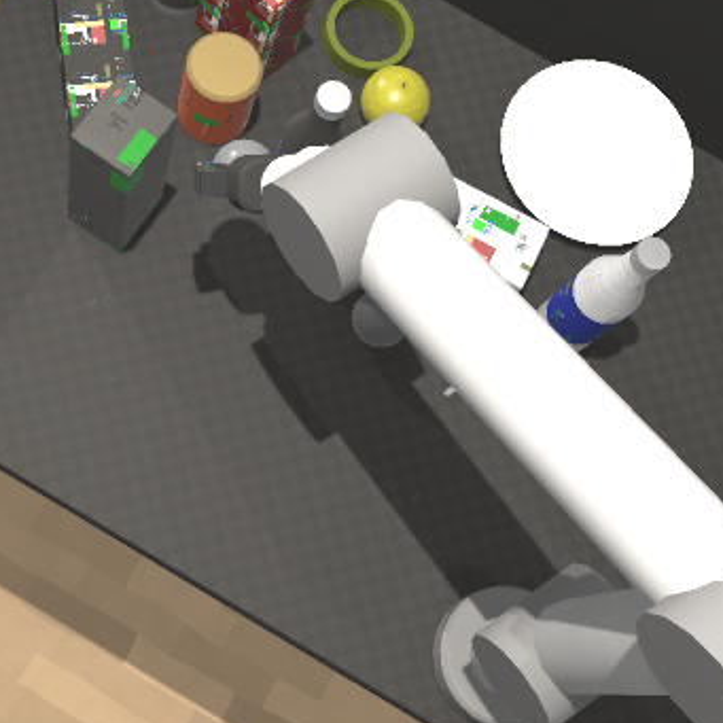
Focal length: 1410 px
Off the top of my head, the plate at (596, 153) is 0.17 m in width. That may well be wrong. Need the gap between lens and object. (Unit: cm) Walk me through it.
Physical size ~ 20.5 cm
Edge pixels: (510, 108), (686, 197)
Size in pixels = sqrt((686 - 510)**2 + (197 - 108)**2) = 197 px
Distance = focal length * physical size / size in pixels = 1410 * 20.5 / 197 = 146.7 cm
